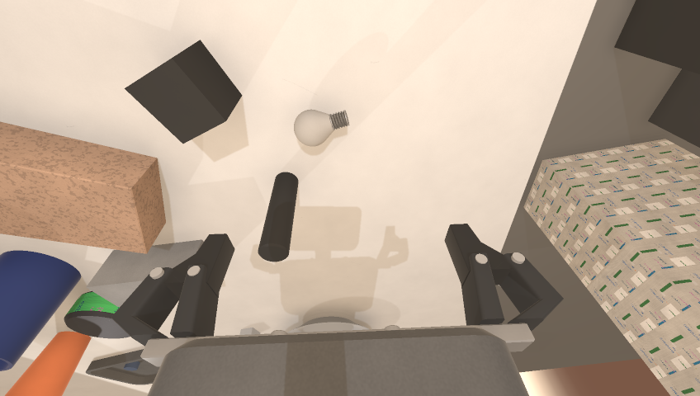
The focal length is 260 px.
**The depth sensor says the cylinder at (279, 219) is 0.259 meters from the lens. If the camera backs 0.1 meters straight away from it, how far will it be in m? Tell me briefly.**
It works out to 0.359 meters.

